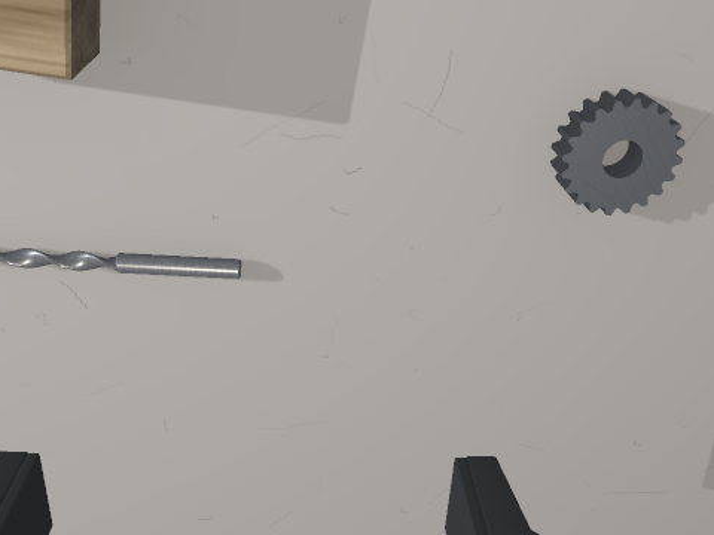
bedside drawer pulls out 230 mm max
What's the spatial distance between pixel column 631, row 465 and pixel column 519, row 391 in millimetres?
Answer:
My estimate is 58 mm.
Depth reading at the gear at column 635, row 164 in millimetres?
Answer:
Estimated at 203 mm.
